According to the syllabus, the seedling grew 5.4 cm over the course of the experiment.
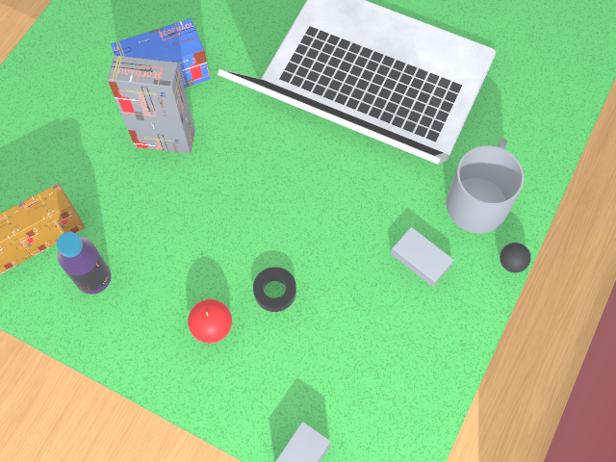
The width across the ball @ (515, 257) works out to 4.1 cm.
